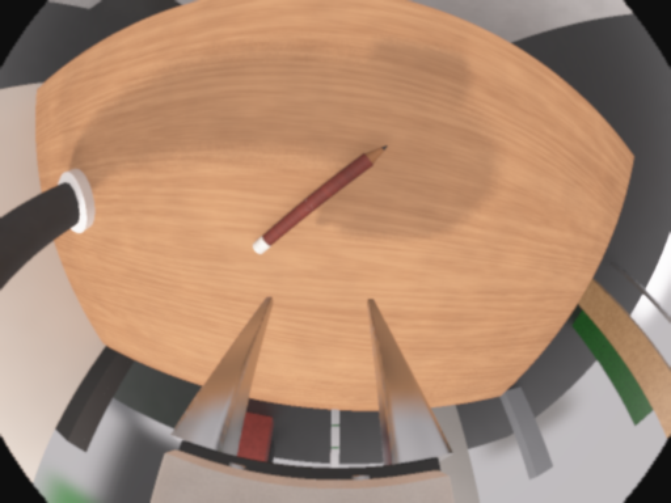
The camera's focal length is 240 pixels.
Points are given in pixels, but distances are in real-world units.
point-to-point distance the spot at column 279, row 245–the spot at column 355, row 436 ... 107.2 inches.
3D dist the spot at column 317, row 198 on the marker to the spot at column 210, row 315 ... 8.3 inches.
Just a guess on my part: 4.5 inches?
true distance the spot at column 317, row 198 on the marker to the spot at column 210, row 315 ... 8.3 inches.
